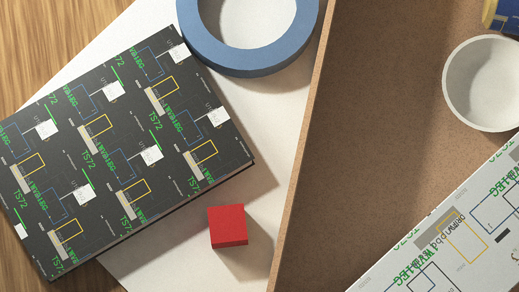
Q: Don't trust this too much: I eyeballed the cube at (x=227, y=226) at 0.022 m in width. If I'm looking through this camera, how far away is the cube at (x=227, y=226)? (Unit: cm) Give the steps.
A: True size ~ 2.7 cm
Endpoints: (209, 228), (246, 223)
Apparent size = sqrt((246 - 209)**2 + (228 - 223)**2) = 37 px
Focal length ~ 1360 px
Depth = focal length * true size / apparent size = 1360 * 2.7 / 37 = 99.2 cm
